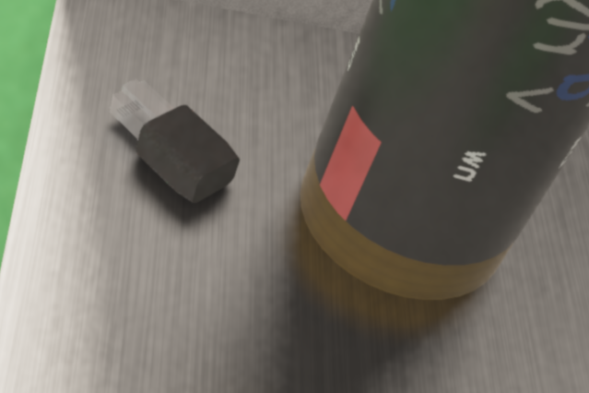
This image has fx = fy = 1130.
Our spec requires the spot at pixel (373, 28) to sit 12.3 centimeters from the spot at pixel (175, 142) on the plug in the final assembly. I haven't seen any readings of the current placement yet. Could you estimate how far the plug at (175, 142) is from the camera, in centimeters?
30
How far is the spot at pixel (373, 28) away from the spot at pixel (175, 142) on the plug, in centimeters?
6.5
